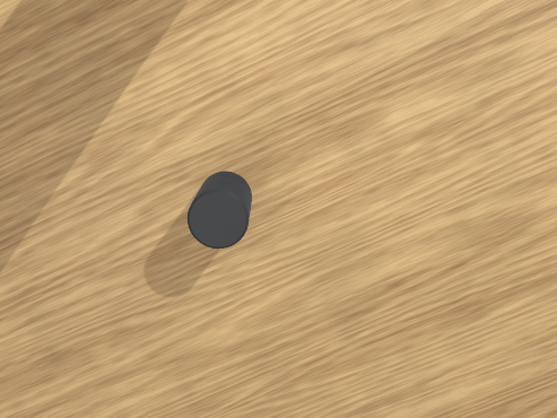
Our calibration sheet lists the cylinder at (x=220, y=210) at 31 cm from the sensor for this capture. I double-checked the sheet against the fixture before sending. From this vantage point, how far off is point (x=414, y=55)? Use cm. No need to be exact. 35
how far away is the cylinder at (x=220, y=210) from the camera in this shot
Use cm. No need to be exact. 31
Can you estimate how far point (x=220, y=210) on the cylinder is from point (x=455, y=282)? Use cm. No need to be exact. 16
